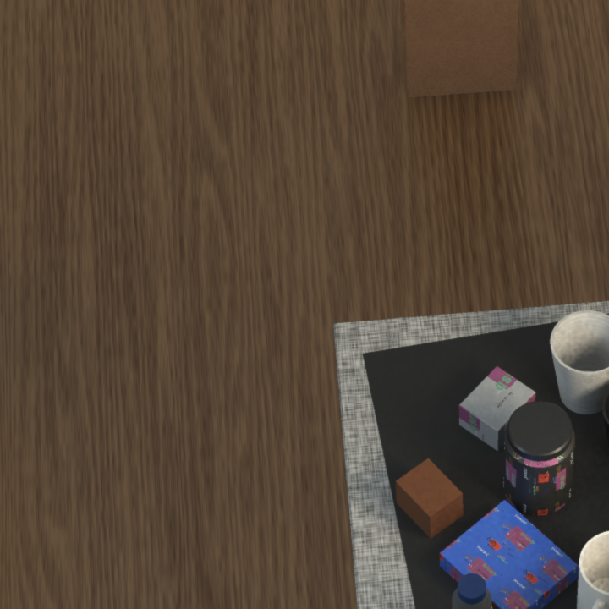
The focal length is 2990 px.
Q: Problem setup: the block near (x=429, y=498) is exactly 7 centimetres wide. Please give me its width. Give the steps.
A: Physical span ≈ 7.0 cm (as stated)
No estimate is needed, so the answer is 7.0 cm.
